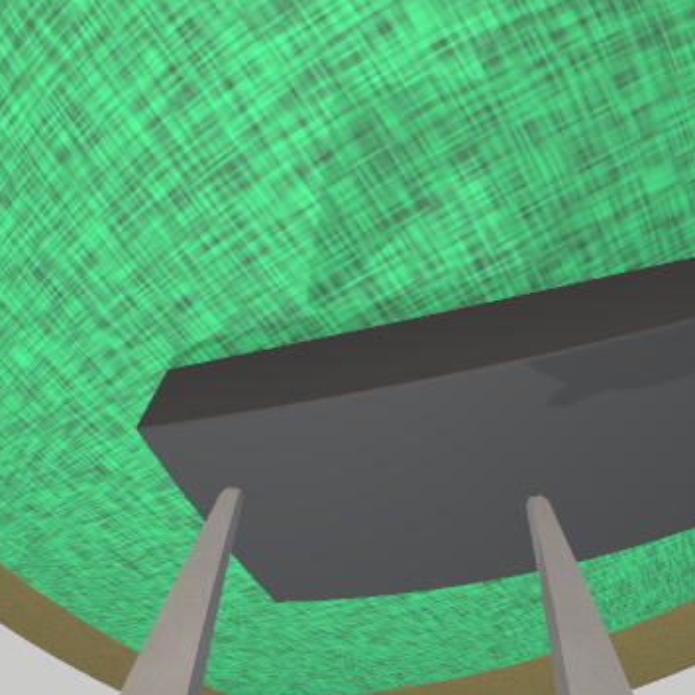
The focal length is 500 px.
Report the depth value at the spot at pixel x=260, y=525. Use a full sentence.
Measured from the camera, the spot at pixel x=260, y=525 is 16 cm away.
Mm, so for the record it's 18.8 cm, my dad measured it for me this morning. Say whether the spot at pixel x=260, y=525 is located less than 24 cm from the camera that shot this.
yep
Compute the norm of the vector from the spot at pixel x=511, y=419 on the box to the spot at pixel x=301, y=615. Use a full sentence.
The Euclidean distance from the spot at pixel x=511, y=419 on the box to the spot at pixel x=301, y=615 measures 24.7 cm.
